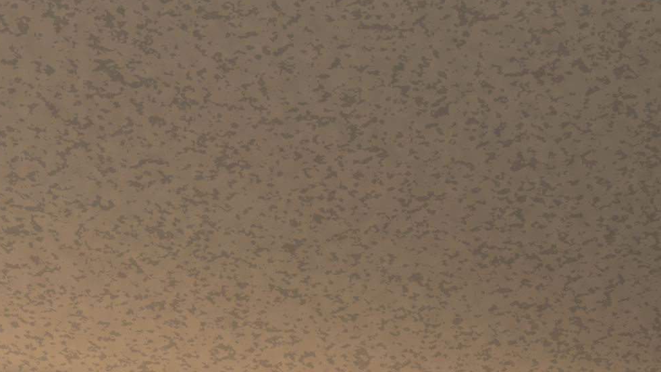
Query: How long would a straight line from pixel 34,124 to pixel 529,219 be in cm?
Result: Between pixel 34,124 and pixel 529,219, the distance is 13.6 cm.
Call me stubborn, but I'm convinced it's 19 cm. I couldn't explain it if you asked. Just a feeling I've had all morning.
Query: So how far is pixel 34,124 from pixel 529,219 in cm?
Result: The distance from pixel 34,124 to pixel 529,219 is 13.6 cm.
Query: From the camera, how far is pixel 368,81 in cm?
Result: The camera sees pixel 368,81 at a depth of 47.4 cm.
